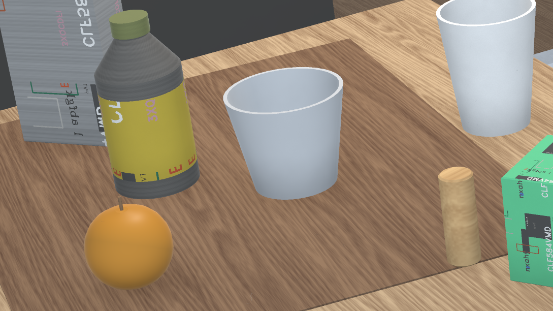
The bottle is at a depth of 1.41 meters.
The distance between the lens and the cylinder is 1.24 meters.
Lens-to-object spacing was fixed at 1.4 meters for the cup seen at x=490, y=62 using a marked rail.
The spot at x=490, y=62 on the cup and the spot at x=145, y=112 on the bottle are 0.26 meters apart.
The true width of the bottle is 0.07 meters.
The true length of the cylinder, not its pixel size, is 0.07 meters.
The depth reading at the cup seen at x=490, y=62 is 1.4 meters.
